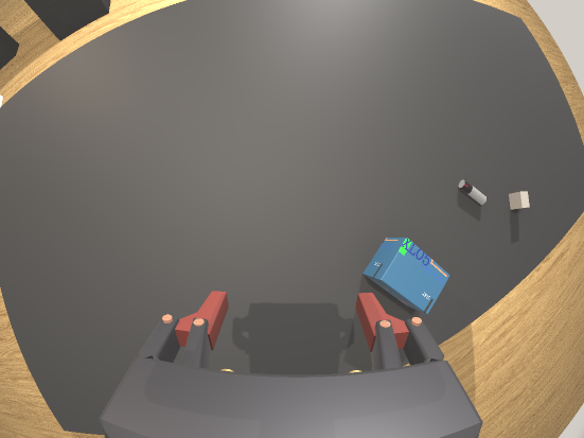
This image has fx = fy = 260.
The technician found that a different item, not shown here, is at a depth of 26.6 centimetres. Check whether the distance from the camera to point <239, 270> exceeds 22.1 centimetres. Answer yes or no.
Yes.
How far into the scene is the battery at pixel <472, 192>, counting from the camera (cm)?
29.1
